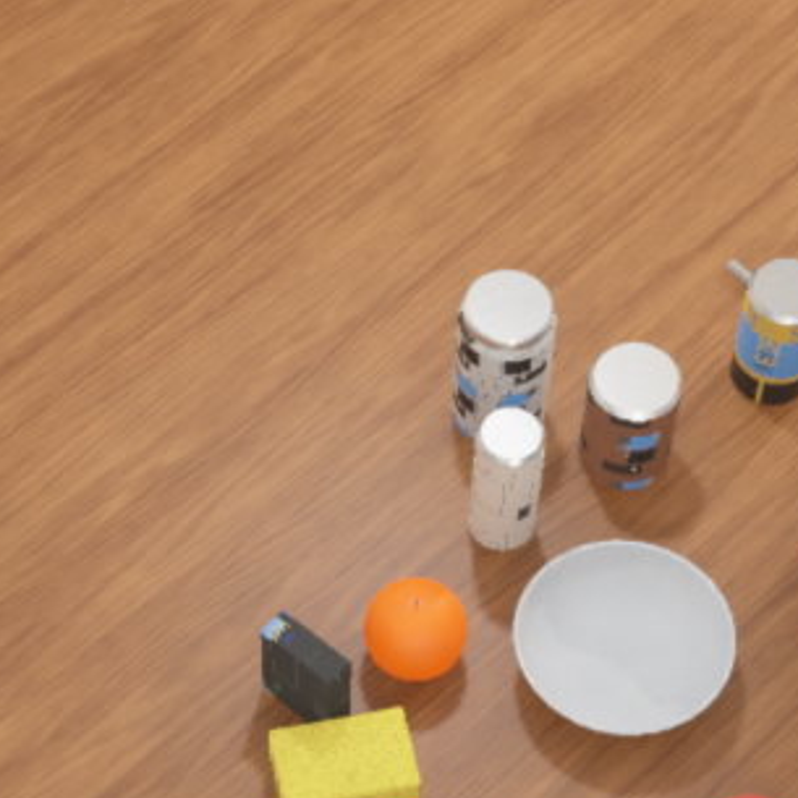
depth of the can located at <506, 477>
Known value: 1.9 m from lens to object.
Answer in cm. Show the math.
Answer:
Distance from the camera ~ 190.0 cm (as stated)
There's nothing to calculate: the depth is 190.0 cm.
